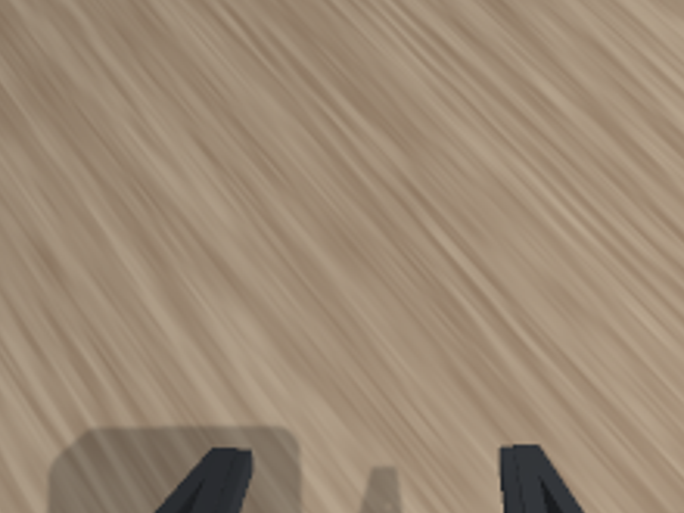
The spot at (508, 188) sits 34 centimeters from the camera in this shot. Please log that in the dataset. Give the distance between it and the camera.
34 centimeters

